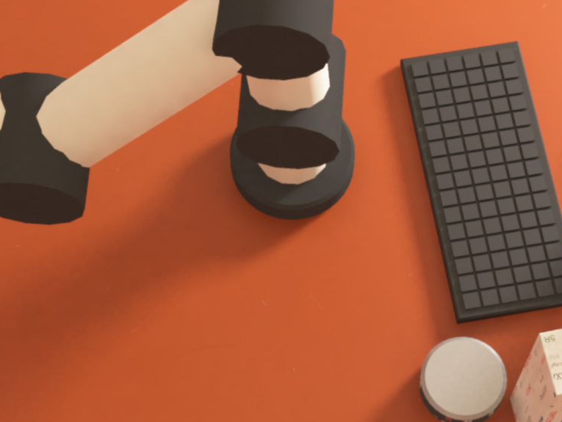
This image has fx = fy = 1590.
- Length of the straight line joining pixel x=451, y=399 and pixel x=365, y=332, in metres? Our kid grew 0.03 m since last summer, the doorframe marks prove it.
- 0.12 m.
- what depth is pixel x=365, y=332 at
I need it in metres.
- 1.61 m.
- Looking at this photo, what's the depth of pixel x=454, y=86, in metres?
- 1.7 m.
